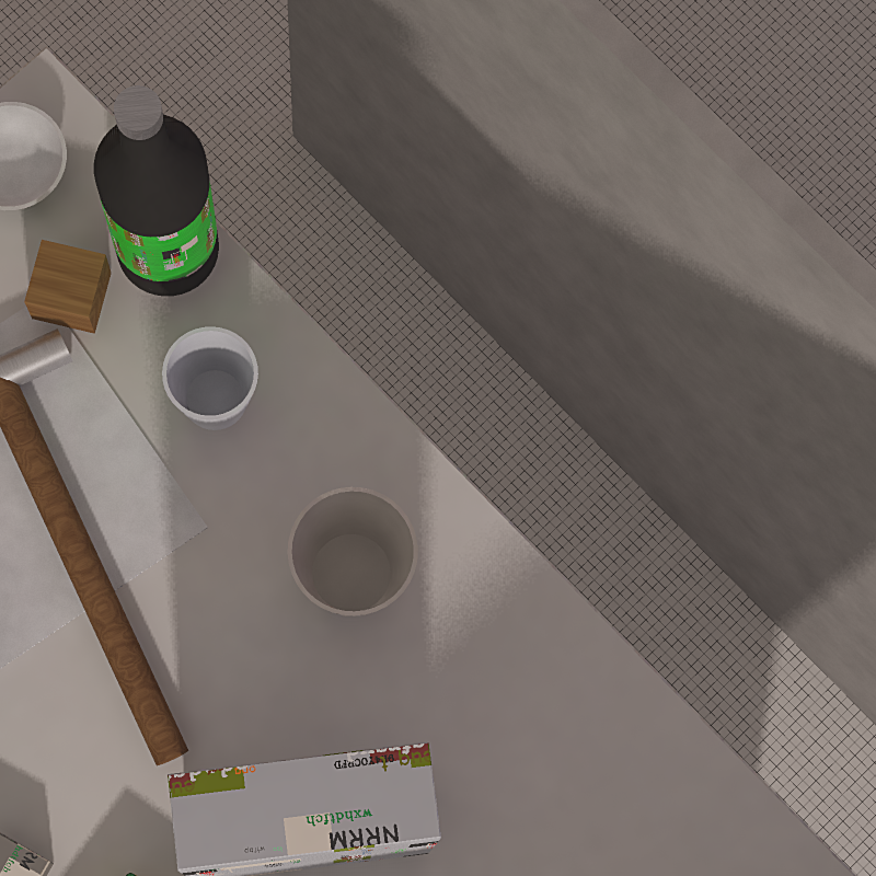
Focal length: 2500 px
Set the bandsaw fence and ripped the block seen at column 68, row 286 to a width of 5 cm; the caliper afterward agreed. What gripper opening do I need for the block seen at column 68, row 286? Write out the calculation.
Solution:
Physical size = 5.0 cm (given)
No estimate is needed, so the answer is 5.0 cm.
